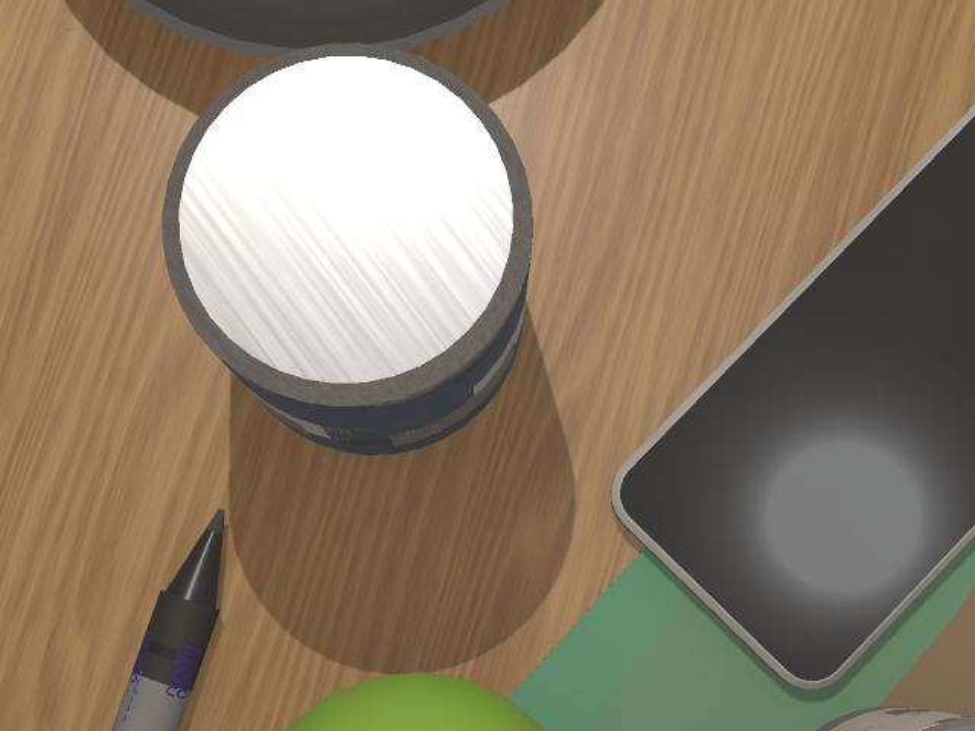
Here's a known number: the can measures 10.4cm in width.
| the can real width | 10.4cm |
